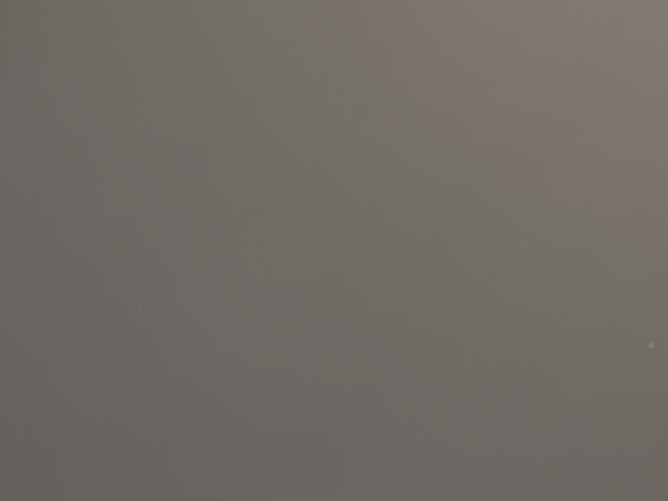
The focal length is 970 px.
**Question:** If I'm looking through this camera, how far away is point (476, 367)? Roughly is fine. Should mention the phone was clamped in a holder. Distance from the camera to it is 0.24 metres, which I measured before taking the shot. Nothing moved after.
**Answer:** 0.24 metres.

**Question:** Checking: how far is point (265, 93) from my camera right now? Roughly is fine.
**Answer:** 0.24 metres.

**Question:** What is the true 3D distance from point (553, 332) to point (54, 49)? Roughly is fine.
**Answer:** 0.14 metres.

